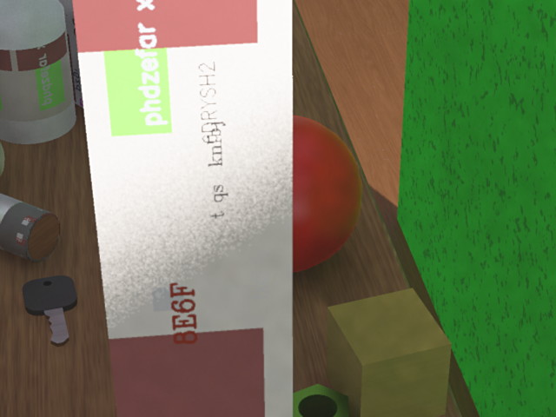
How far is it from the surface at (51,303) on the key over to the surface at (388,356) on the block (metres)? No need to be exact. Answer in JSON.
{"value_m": 0.18}

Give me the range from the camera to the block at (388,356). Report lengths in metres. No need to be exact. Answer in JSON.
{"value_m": 0.52}

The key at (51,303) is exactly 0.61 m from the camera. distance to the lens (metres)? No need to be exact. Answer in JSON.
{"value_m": 0.61}

